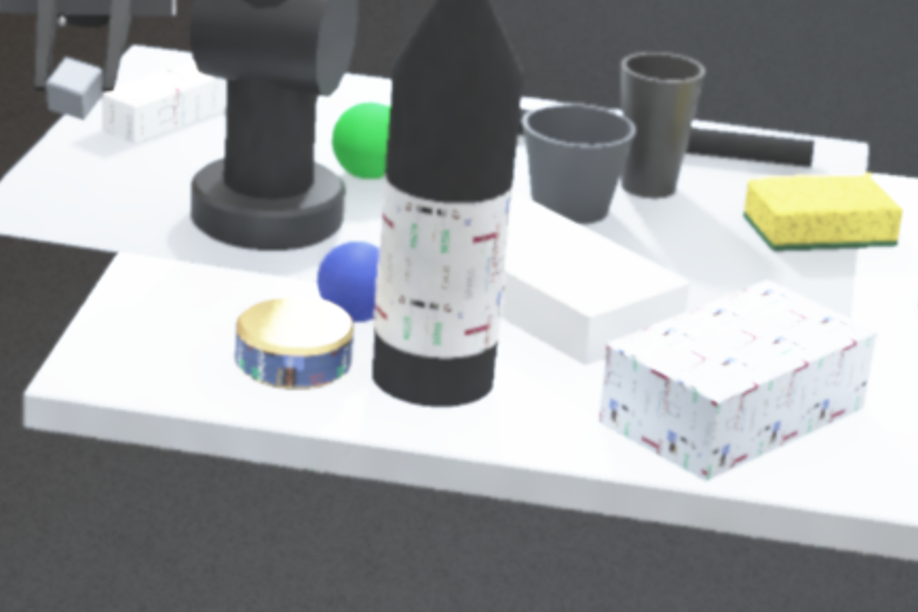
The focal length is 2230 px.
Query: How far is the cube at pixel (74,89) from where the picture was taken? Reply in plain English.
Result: The scene depth at the cube at pixel (74,89) is 1.39 m.
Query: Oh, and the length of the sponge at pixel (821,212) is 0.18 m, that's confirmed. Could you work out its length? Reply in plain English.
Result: The span of the sponge at pixel (821,212) along its longest direction is 0.18 m.
